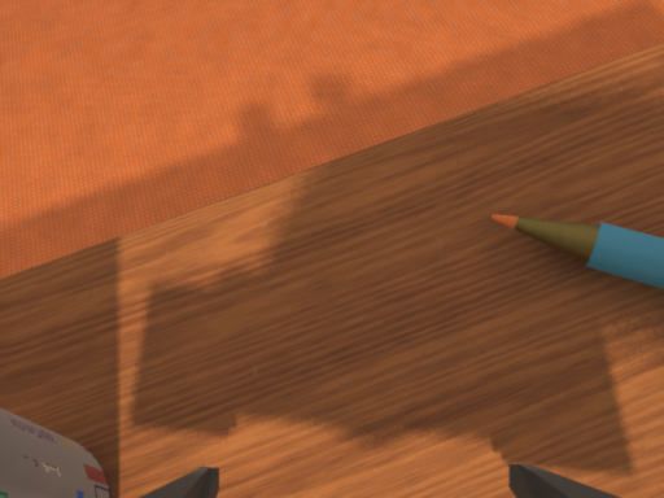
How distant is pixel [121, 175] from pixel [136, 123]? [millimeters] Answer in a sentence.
The direct distance between pixel [136, 123] and pixel [121, 175] works out to 143 mm.
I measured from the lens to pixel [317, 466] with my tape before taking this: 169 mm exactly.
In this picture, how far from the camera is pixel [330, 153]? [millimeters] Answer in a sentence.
Measured from the camera, pixel [330, 153] is 1193 mm away.
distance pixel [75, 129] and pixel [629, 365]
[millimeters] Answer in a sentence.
As the crow flies, pixel [75, 129] to pixel [629, 365] is 1362 mm.
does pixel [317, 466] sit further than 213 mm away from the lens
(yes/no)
no
